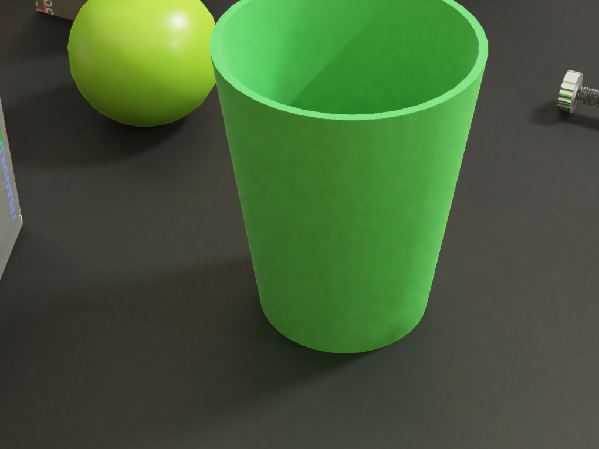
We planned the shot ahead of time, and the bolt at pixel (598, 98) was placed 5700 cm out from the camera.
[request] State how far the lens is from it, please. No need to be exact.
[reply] About 59 cm, going by the photo. Is 5700 cm a typo?
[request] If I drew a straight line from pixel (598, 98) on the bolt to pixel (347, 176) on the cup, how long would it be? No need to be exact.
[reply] 21 cm.
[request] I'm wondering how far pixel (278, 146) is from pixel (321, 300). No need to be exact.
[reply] 7 cm.
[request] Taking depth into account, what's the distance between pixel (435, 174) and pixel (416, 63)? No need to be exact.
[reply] 6 cm.
